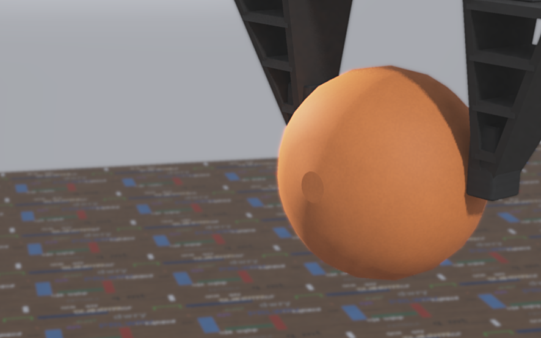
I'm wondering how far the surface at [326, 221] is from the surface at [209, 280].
The vector from the surface at [209, 280] to the surface at [326, 221] has a length of 305.2 cm.
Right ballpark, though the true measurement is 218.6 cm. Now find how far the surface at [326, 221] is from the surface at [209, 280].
The surface at [209, 280] and the surface at [326, 221] are 218.6 cm apart.
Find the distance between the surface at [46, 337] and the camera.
The distance from the camera to the surface at [46, 337] is 214 cm.
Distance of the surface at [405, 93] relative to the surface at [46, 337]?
The straight-line distance between the surface at [46, 337] and the surface at [405, 93] is 195 cm.
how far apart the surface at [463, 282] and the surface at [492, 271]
As the crow flies, the surface at [463, 282] to the surface at [492, 271] is 9.3 cm.
